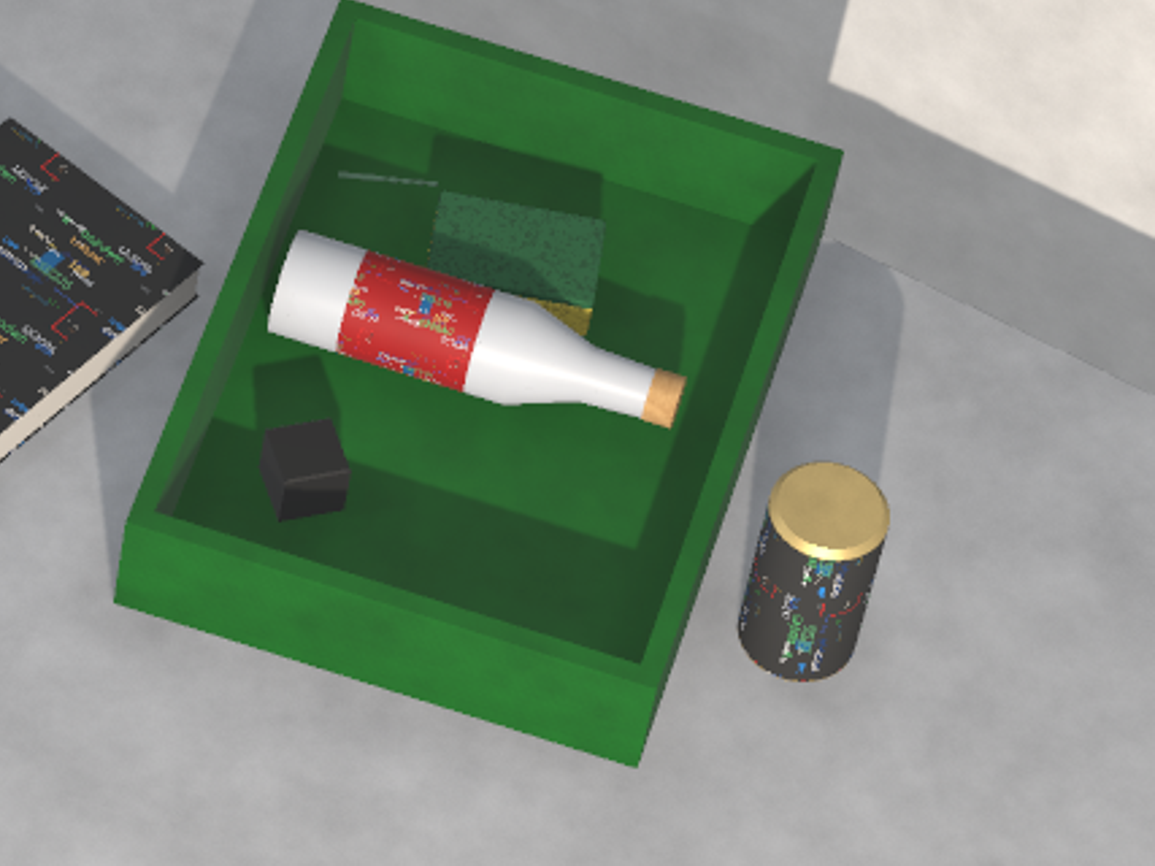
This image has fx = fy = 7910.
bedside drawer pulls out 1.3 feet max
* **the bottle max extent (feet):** 0.8
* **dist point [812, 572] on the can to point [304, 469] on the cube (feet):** 1
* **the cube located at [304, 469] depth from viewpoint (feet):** 14.2
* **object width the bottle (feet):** 0.2
